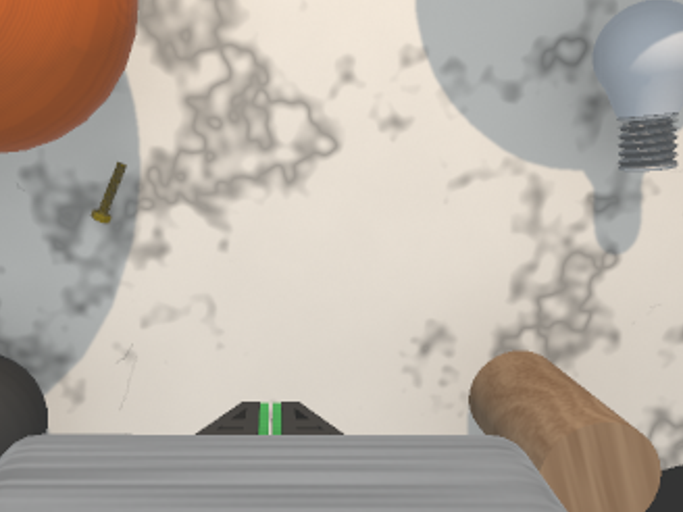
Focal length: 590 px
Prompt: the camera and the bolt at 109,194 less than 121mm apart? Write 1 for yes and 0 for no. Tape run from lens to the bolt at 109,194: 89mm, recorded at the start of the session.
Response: 1

